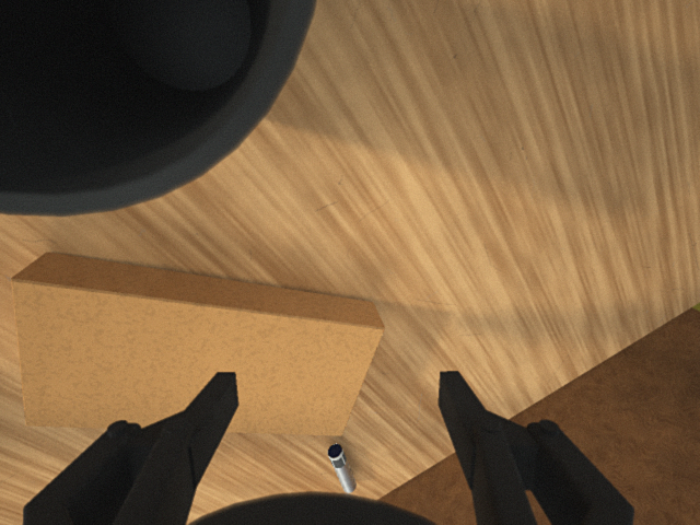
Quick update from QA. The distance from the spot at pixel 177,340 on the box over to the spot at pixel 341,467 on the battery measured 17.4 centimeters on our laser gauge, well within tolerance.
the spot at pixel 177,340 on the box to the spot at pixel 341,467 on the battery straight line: 17.4 centimeters
